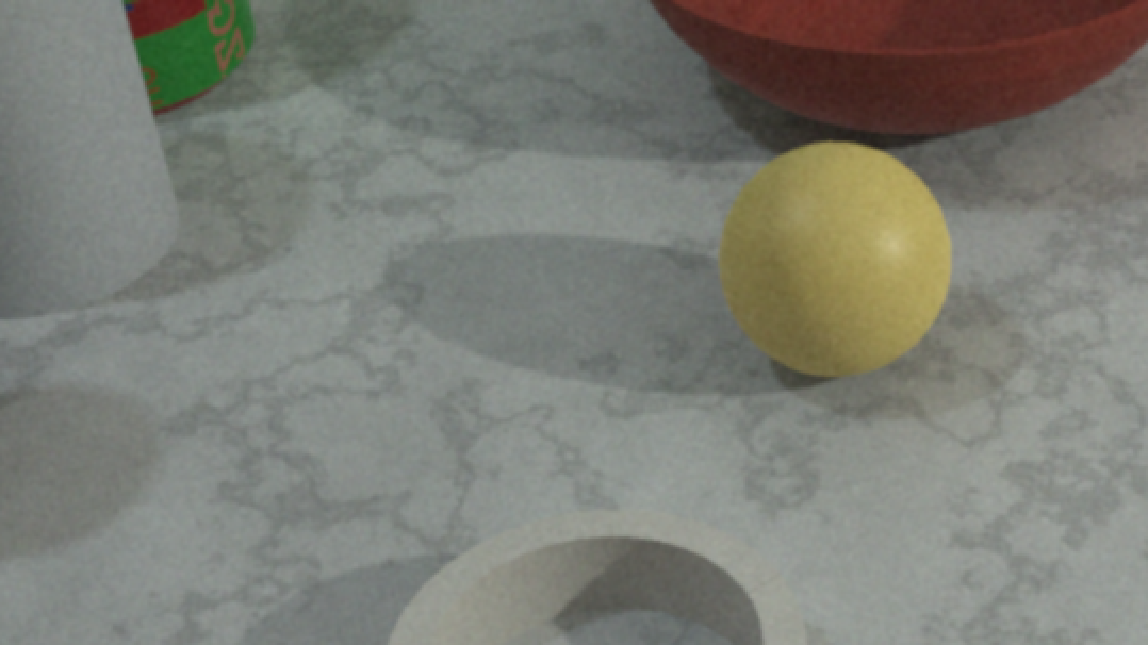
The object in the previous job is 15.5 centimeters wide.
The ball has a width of 6 centimeters.
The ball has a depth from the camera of 58.4 centimeters.
